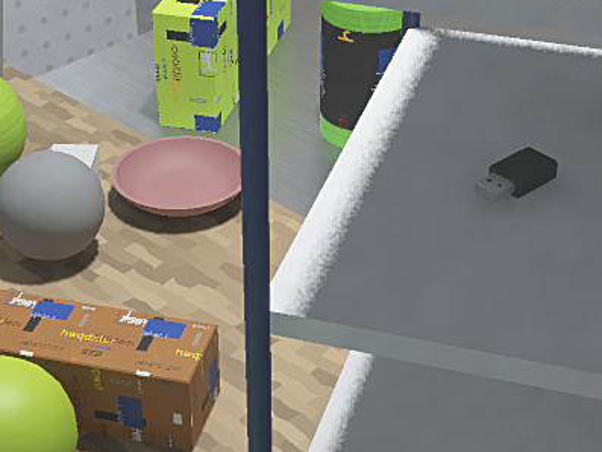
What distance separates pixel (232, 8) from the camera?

Pixel (232, 8) sits about 85.3 cm away.

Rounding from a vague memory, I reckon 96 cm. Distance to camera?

85.3 cm.

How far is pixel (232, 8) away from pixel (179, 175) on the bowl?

That's roughly 12.8 cm.

